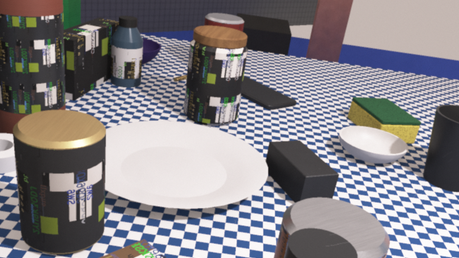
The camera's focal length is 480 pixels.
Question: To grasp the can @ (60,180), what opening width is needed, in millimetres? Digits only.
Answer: 71

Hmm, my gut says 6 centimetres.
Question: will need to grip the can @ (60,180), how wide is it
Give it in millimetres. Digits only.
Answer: 71

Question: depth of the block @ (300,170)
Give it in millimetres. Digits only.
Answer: 539

